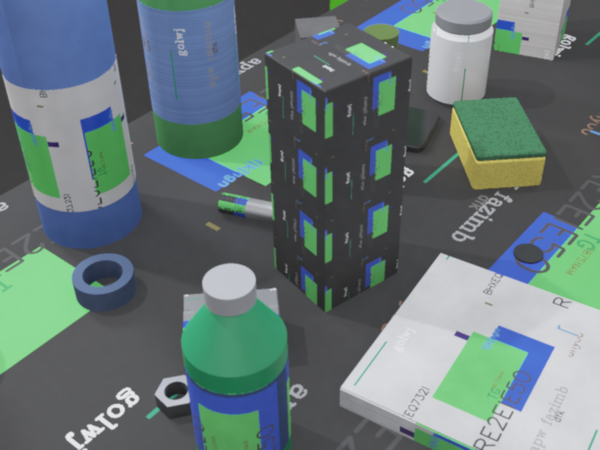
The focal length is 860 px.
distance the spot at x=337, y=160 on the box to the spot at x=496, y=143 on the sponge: 251 mm
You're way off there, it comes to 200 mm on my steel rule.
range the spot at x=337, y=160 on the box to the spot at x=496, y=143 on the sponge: 200 mm
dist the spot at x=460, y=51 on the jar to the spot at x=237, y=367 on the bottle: 395 mm
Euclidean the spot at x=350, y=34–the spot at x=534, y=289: 191 mm
